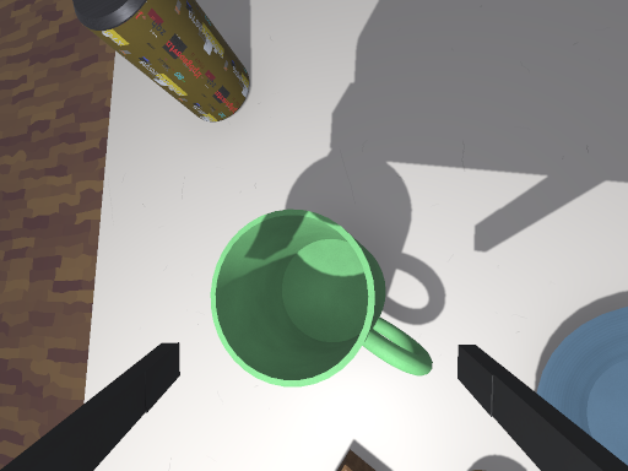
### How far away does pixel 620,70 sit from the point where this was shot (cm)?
21.1 cm

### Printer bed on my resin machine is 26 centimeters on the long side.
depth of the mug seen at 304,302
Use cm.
24.5 cm

